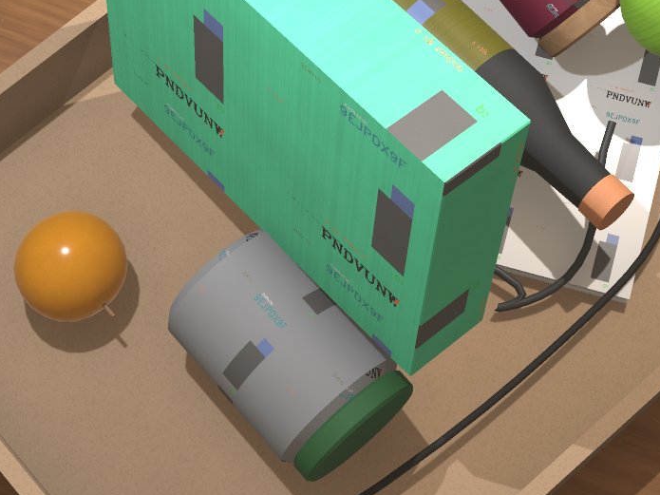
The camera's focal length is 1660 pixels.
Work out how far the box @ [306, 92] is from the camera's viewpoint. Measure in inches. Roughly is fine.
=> 32in
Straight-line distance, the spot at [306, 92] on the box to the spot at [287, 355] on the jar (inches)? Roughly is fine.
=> 7in
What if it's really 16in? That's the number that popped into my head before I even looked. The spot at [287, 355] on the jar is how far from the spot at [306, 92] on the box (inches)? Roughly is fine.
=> 7in
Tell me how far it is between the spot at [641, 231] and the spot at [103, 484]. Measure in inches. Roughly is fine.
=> 14in
